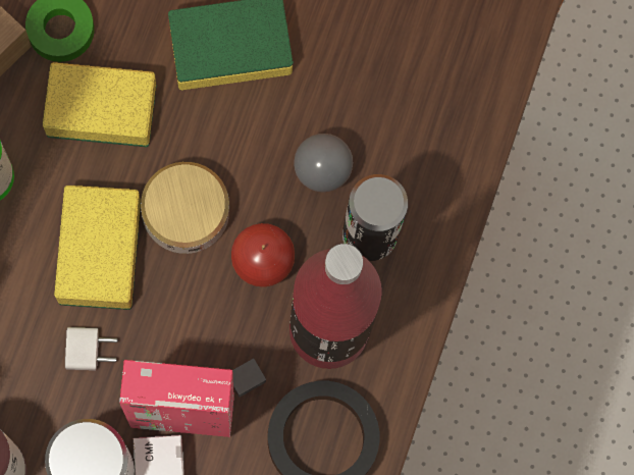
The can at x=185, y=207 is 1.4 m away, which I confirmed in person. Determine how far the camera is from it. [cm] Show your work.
Distance = 140.0 cm (your figure)
No estimate is needed, so the answer is 140.0 cm.
